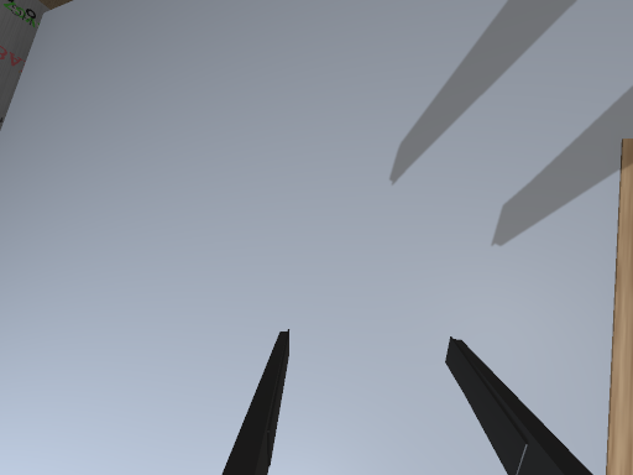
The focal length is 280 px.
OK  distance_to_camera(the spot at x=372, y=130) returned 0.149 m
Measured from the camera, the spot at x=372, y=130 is 0.149 m away.
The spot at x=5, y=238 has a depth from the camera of 0.247 m.
